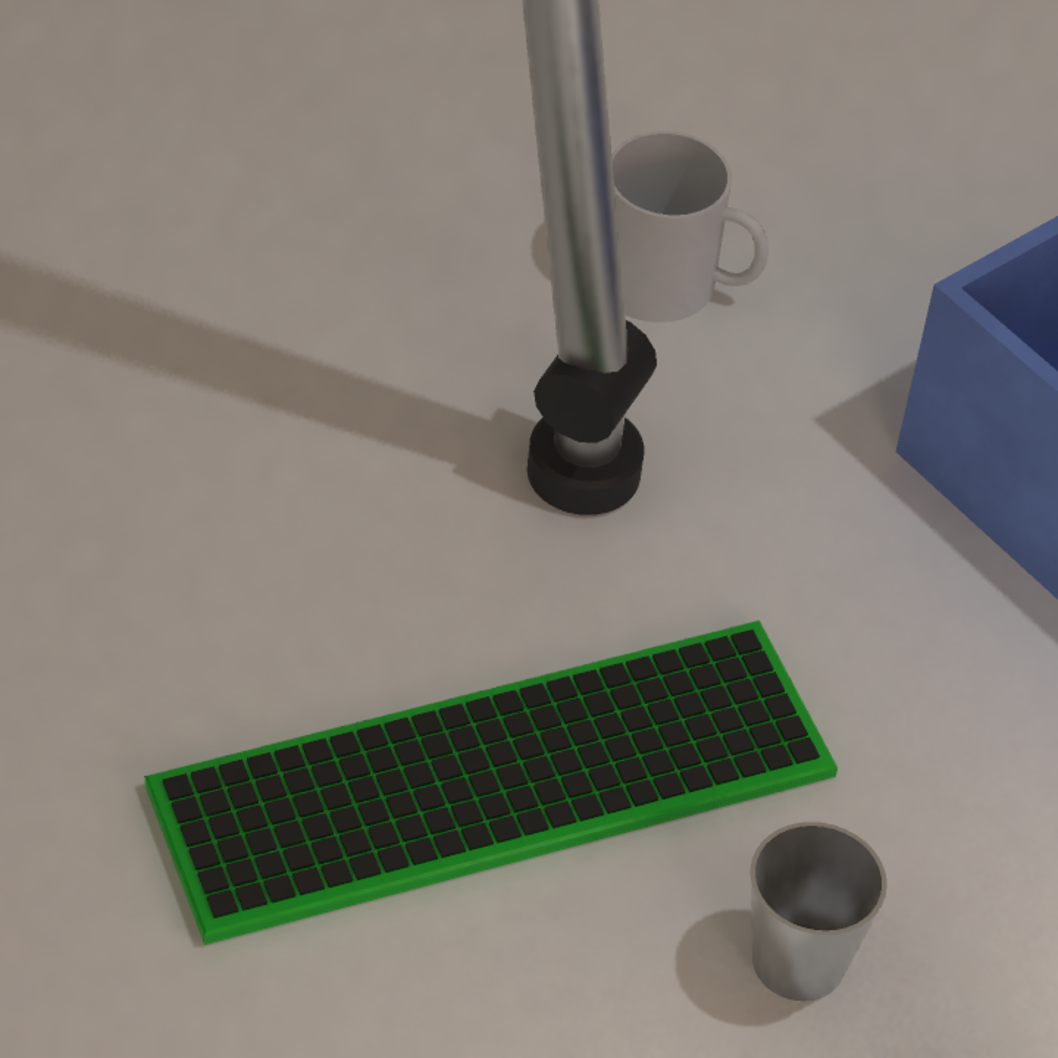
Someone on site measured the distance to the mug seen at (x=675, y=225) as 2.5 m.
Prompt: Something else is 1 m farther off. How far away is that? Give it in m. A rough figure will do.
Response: 3.5 m

